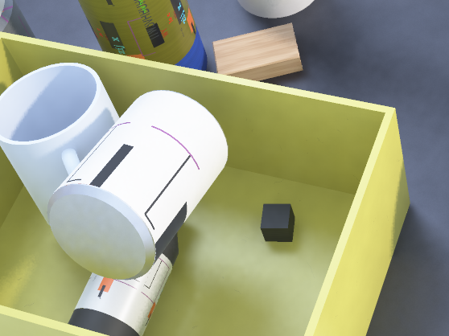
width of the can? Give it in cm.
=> 7cm
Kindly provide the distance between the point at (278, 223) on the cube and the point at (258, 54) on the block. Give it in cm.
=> 16cm
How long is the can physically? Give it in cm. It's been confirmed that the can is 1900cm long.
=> It looks closer to 13cm, so I'd double-check that 1900cm.
